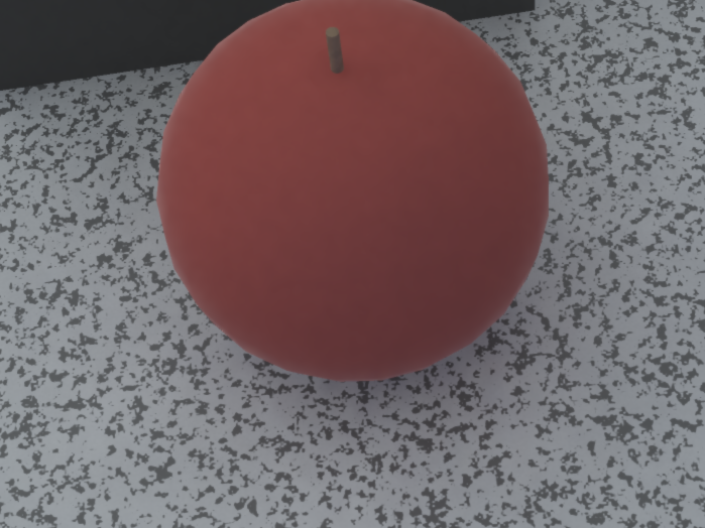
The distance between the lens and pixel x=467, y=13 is 45.7 cm.
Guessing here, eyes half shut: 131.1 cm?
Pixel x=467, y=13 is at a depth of 45.7 cm.
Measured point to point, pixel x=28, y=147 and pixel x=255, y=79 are 10.7 cm apart.
